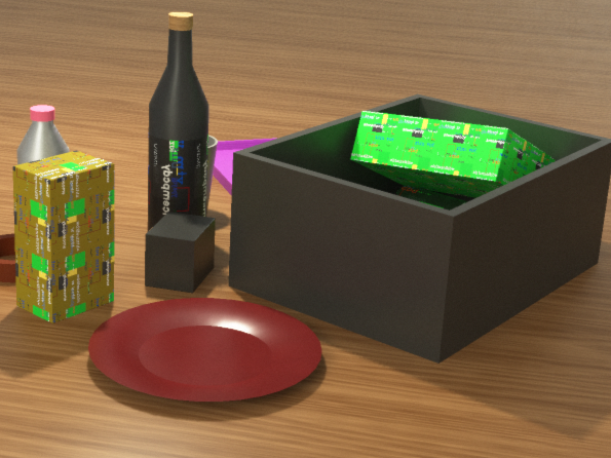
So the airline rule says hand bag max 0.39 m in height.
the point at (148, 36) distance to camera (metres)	2.81
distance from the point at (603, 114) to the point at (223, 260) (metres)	1.06
